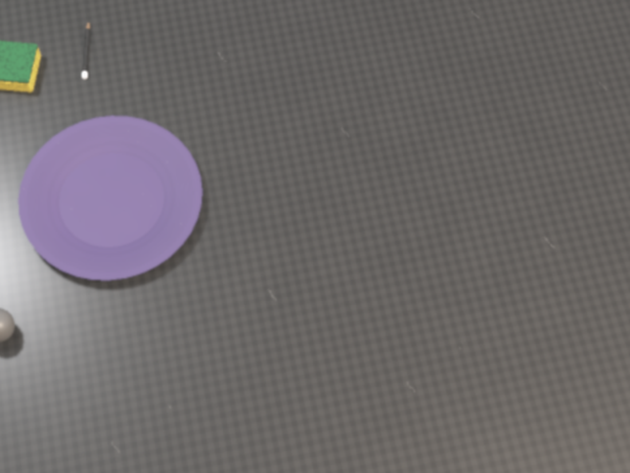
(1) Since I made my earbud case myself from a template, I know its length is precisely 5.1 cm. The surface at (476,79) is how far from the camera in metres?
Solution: Approximately 1.66 m.
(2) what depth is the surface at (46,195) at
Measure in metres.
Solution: Approximately 1.56 m.
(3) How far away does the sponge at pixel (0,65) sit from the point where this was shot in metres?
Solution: Approximately 1.62 m.
